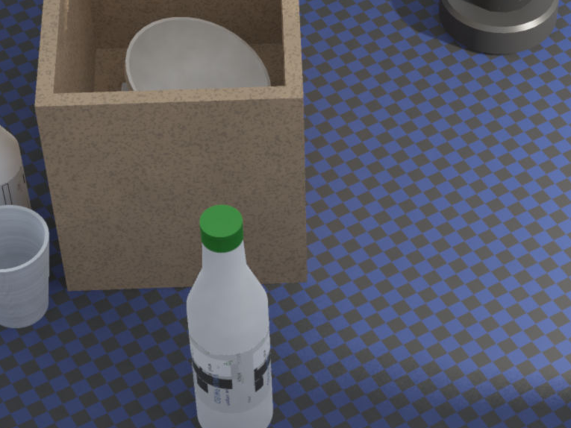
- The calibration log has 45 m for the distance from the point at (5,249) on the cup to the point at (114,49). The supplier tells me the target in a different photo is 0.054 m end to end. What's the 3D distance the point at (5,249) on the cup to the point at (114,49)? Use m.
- Roughly 0.29 m. The 45 m figure must have the wrong number or unit.
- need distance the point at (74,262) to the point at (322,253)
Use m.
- 0.21 m
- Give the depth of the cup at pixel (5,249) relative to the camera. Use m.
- 1.52 m
